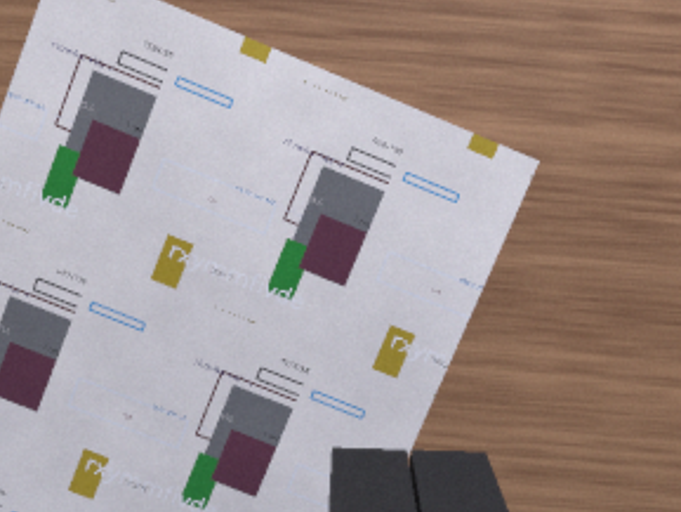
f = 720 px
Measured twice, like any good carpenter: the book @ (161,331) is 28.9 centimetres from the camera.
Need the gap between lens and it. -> 28.9 centimetres
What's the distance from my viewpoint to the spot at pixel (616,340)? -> 30.6 centimetres
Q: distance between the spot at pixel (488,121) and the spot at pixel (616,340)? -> 10.8 centimetres
